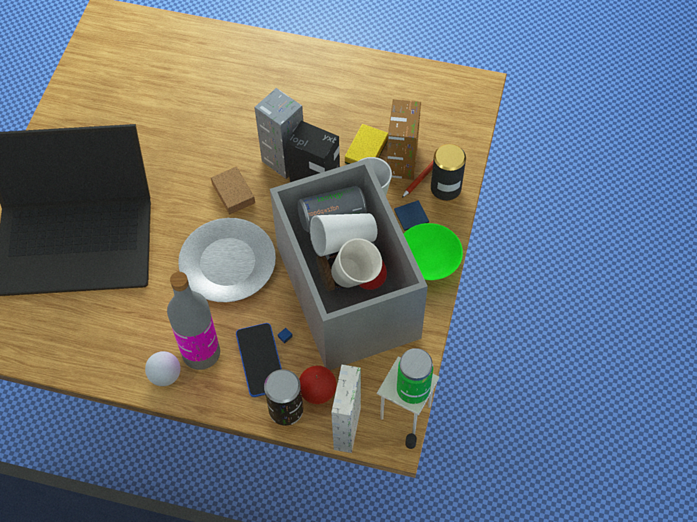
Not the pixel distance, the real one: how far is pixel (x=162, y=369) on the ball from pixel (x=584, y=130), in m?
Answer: approximately 1.65 m
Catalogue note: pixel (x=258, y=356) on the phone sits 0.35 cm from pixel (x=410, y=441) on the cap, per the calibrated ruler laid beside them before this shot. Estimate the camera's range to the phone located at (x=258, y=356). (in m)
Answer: approximately 2.1 m
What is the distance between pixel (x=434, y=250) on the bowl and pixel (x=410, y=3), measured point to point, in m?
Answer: approximately 1.44 m
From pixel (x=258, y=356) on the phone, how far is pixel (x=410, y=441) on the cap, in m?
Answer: Roughly 0.35 m. The 0.35 cm figure must have the wrong number or unit.
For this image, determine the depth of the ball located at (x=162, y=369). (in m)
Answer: approximately 2.03 m
